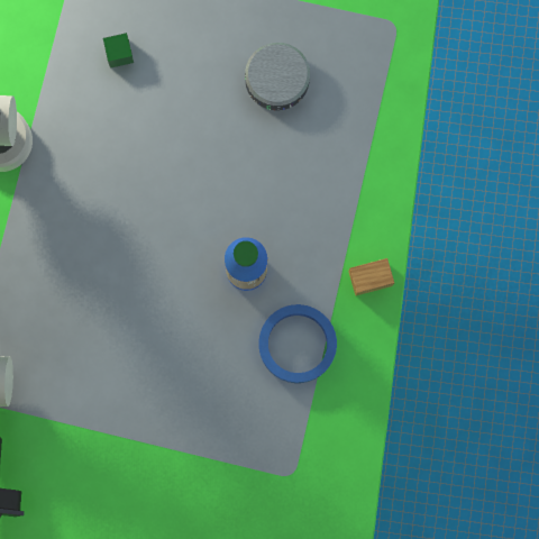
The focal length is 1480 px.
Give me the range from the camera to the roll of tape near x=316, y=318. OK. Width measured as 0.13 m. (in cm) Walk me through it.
Physical span ≈ 13.0 cm (given)
Edge pixels: (259, 343), (336, 343)
Span in the image = 336 − 259 = 77 px
Depth = focal length × physical span ÷ span in the image = 1480 × 13.0 ÷ 77 = 249.9 cm
